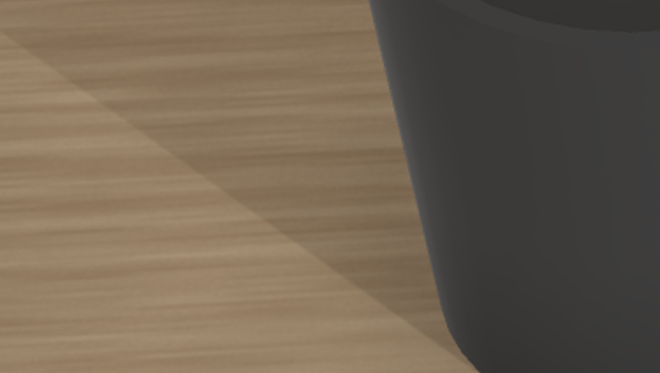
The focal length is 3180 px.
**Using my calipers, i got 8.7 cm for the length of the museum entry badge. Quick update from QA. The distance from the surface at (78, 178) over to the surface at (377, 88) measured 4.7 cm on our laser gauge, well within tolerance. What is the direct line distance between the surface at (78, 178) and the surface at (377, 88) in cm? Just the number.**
4.7

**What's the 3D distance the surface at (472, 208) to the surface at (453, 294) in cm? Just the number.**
2.9

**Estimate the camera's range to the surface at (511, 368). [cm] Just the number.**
43.1

